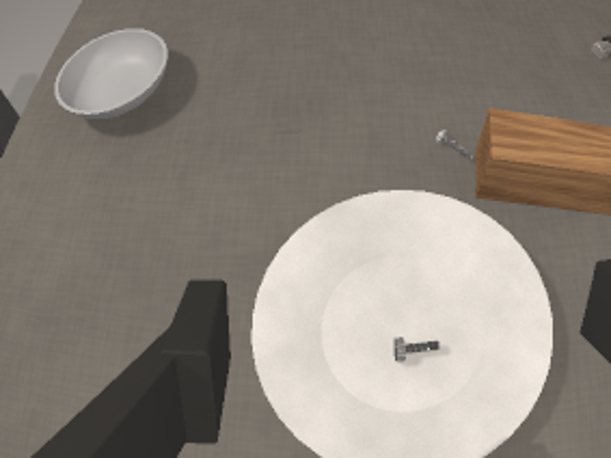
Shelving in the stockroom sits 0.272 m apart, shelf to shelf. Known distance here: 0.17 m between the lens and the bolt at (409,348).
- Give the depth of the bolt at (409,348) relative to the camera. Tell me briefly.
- Depth: 0.17 m.
